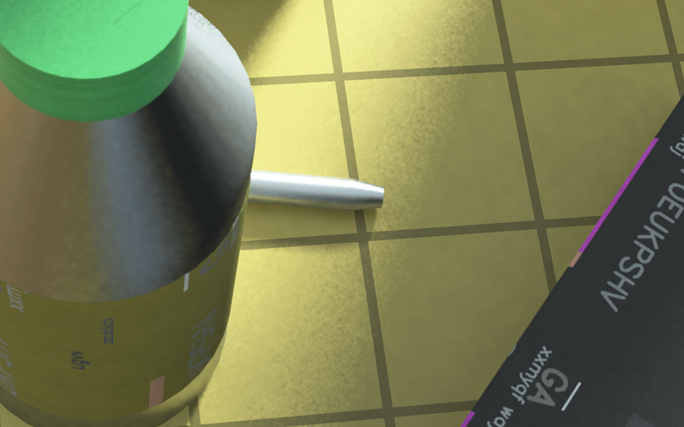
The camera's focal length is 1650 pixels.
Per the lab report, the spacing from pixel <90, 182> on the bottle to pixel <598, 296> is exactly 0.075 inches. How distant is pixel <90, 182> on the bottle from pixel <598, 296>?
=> That 0.075 inches doesn't fit this picture. I'd estimate 3.9 inches.
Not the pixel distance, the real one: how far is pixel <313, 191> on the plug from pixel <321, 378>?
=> 1.7 inches
